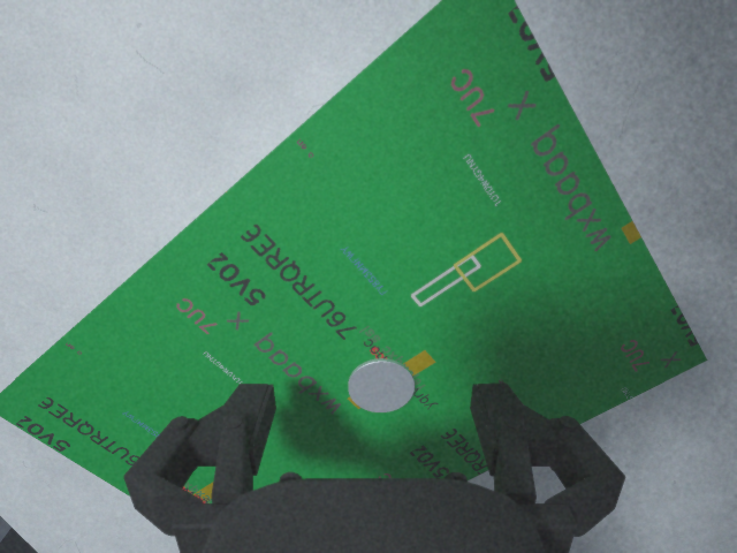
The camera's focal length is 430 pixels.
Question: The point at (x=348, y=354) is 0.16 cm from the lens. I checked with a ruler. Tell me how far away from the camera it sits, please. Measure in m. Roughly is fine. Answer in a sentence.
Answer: About 0.16 meters, going by the photo. Is 0.16 cm a typo?

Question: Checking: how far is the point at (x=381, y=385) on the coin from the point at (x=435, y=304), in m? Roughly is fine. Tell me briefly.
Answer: Around 0.04 meters, point to point.

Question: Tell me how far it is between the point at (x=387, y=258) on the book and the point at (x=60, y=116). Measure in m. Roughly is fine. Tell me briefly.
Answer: Approximately 0.12 meters.

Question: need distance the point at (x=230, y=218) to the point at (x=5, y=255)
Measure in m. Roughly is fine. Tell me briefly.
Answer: approx 0.1 meters

